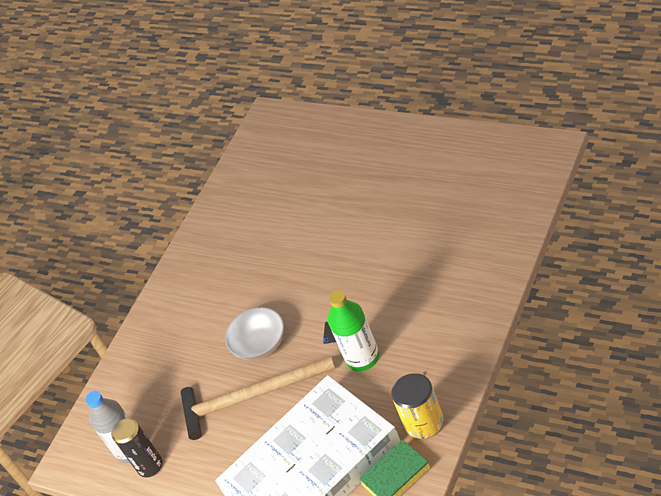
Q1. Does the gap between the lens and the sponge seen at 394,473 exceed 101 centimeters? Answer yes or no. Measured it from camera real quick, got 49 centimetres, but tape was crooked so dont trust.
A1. Yes

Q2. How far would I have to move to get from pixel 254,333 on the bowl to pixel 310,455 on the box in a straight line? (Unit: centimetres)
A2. I'd say 37 centimeters.

